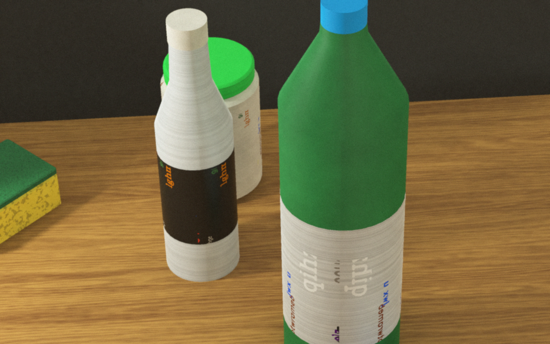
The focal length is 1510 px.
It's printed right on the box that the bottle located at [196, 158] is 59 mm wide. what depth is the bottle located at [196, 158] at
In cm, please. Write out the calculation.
Real size ~ 5.9 cm, as given
Edges: (156, 147), (233, 142)
Apparent size = sqrt((233 - 156)**2 + (147 - 142)**2) = 77 px
Distance from the camera = focal length * real size / apparent size = 1510 * 5.9 / 77 = 115.7 cm
